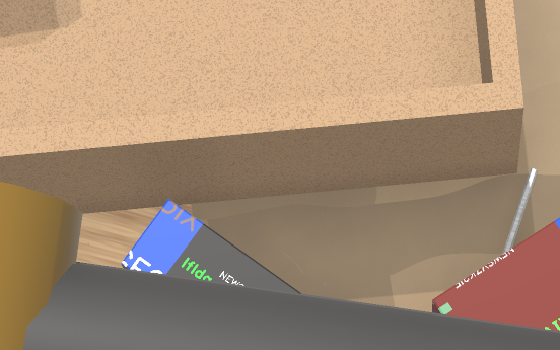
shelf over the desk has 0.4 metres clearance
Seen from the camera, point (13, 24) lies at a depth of 2.2 metres.
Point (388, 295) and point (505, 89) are 0.2 metres apart.
